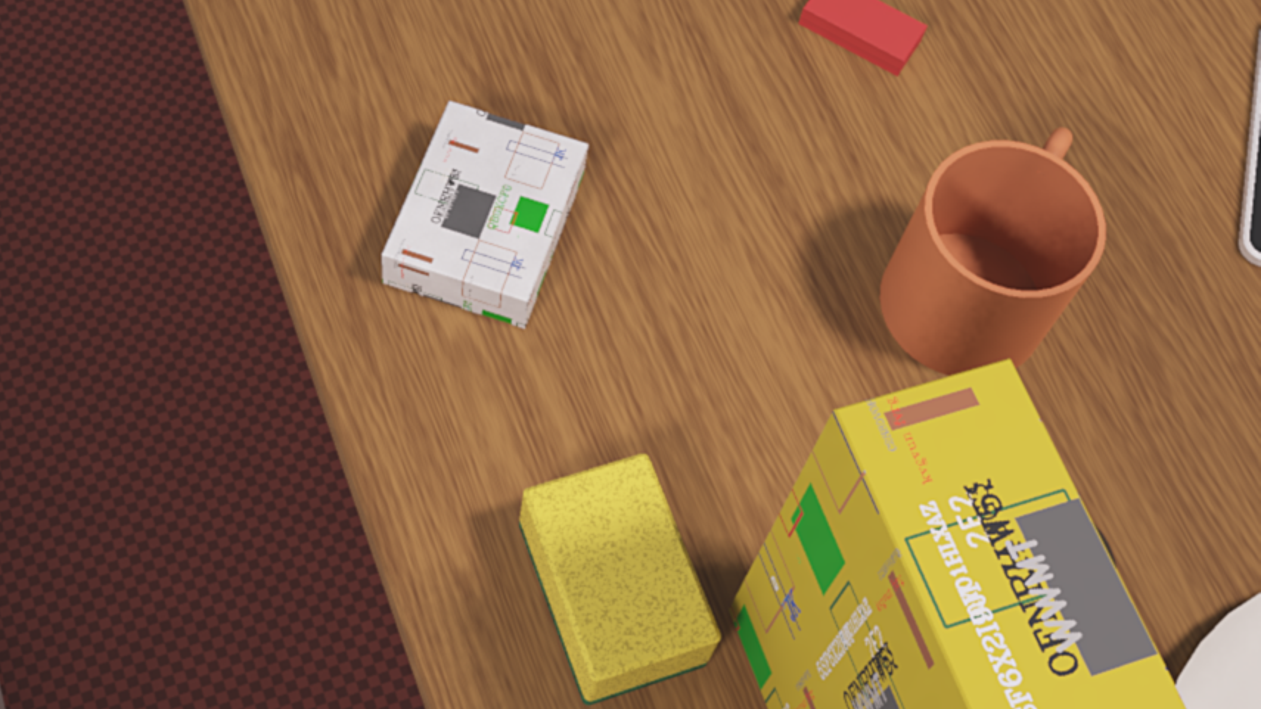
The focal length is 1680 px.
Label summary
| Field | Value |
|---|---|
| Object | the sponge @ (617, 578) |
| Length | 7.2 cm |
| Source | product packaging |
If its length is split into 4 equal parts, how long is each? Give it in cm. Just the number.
1.8
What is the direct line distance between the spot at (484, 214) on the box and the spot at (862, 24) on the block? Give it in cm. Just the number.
18.2
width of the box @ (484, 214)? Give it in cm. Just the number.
5.6
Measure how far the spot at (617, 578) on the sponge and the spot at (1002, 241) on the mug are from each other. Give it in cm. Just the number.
21.2
